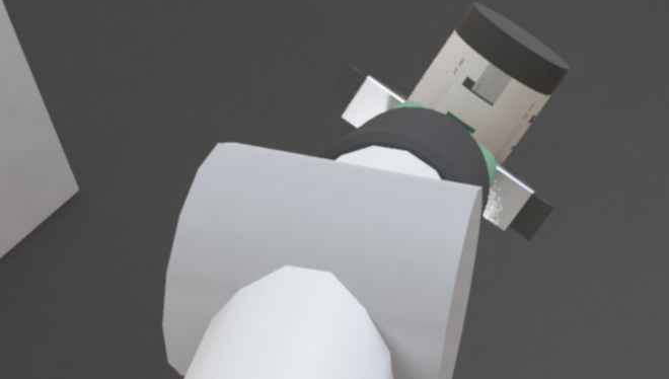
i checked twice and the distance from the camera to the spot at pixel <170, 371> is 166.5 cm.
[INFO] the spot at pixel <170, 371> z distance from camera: 166.5 cm.
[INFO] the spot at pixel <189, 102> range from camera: 195.5 cm.
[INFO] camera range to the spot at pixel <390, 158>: 40.1 cm.
